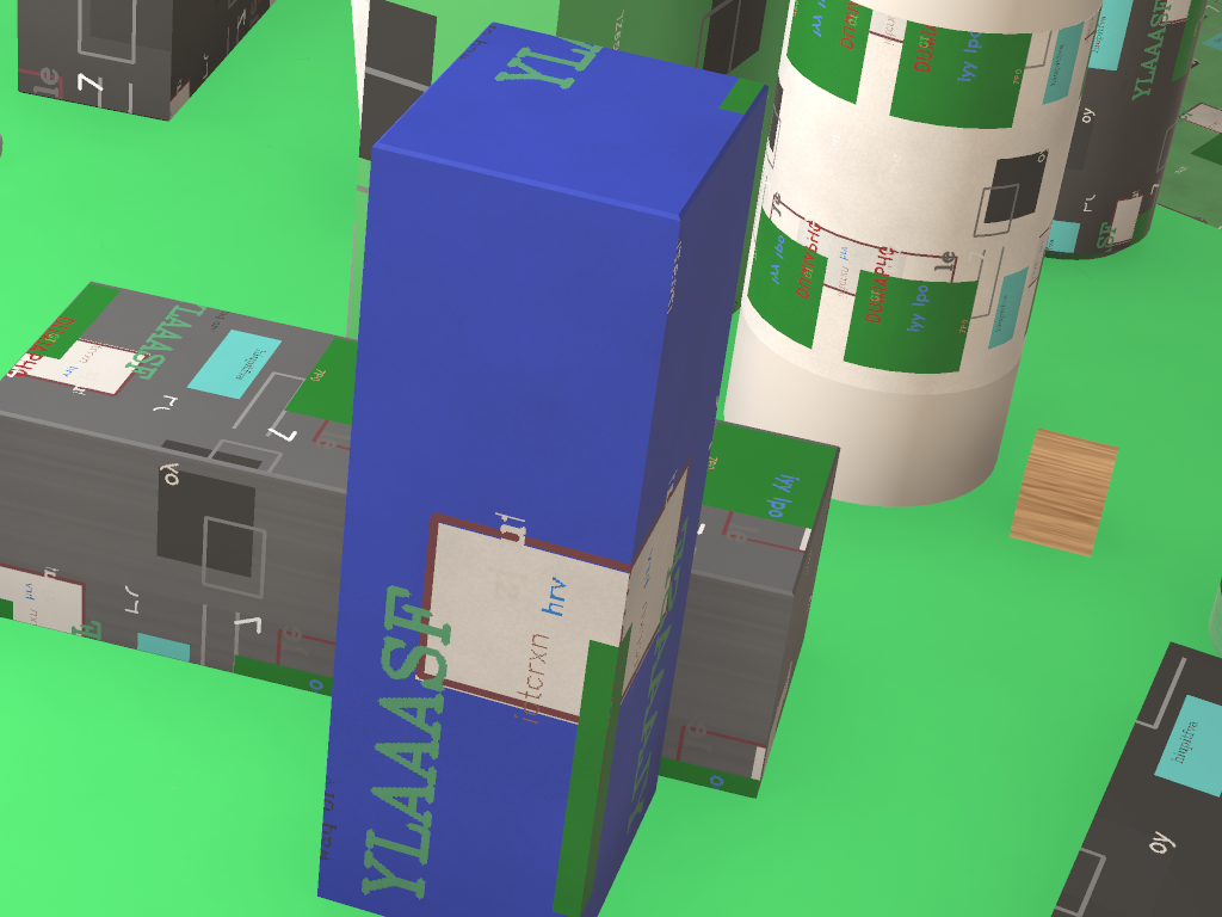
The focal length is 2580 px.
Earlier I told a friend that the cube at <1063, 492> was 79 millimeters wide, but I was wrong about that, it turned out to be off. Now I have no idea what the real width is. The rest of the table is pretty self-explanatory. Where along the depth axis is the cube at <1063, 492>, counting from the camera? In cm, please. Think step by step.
True size ≈ 2.4 cm
Opposite edges: (1023, 482), (1104, 502)
Size in the image = √((1104 − 1023)² + (502 − 482)²) = 83 px
Depth = focal length × true size / size in the image = 2580 × 2.4 / 83 = 74.6 cm
